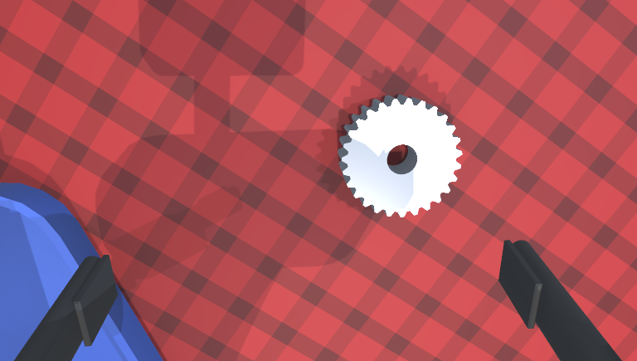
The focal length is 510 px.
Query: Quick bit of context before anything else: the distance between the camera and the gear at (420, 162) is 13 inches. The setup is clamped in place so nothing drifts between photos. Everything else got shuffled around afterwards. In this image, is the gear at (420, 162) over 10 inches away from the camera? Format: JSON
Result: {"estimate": true}
